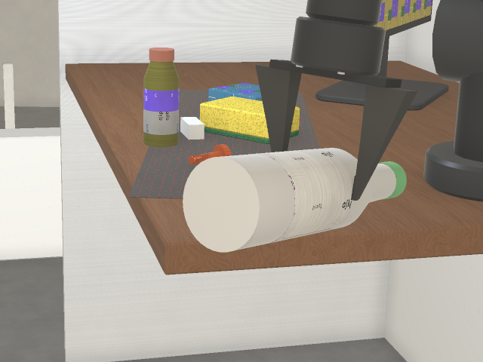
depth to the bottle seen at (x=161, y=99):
114.4 cm
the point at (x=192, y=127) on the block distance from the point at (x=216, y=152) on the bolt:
13.3 cm
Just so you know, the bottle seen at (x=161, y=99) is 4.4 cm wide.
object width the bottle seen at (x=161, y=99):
4.4 cm
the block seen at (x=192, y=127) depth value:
127.3 cm
